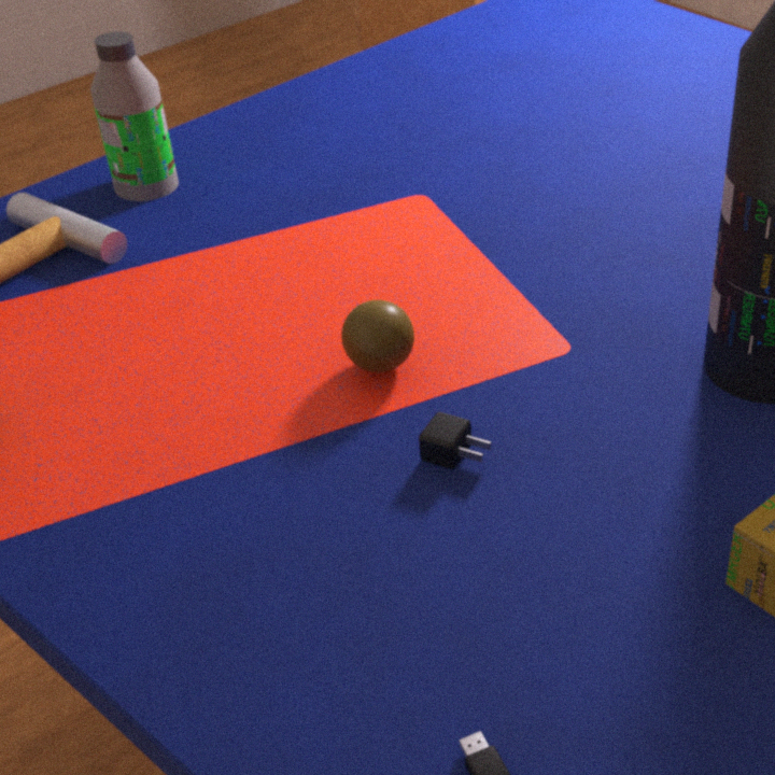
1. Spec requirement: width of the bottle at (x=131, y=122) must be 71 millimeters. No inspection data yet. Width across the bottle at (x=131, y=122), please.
54 millimeters
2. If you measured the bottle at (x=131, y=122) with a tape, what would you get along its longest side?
138 millimeters
